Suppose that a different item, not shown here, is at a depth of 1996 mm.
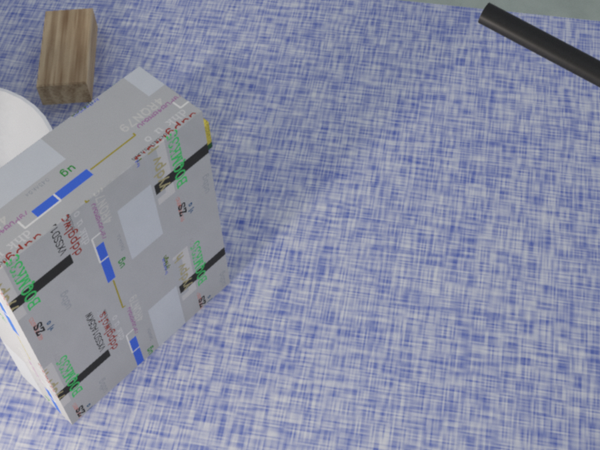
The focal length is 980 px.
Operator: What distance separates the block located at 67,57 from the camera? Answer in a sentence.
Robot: The z-distance from the camera to the block located at 67,57 is 914 mm.
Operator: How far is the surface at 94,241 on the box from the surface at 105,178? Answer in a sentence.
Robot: A string stretched from the surface at 94,241 on the box to the surface at 105,178 would measure 45 mm.
